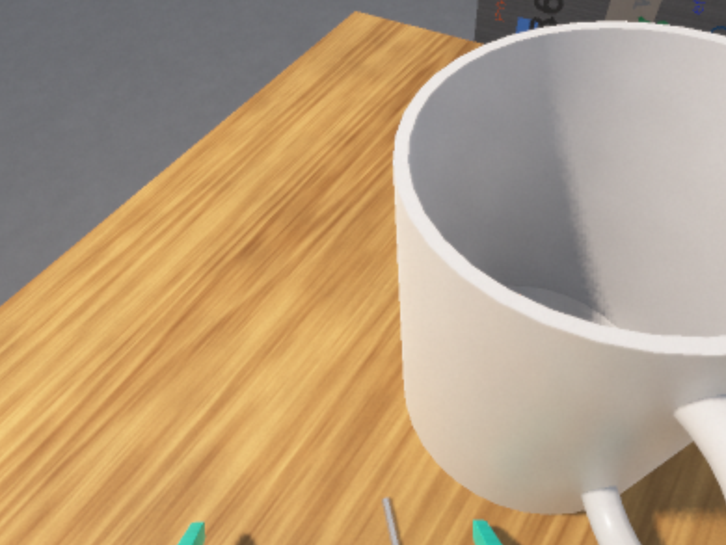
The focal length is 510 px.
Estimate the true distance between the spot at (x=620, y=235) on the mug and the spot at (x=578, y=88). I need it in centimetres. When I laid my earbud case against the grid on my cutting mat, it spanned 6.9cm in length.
about 5.7cm
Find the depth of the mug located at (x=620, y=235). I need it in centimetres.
about 17.5cm
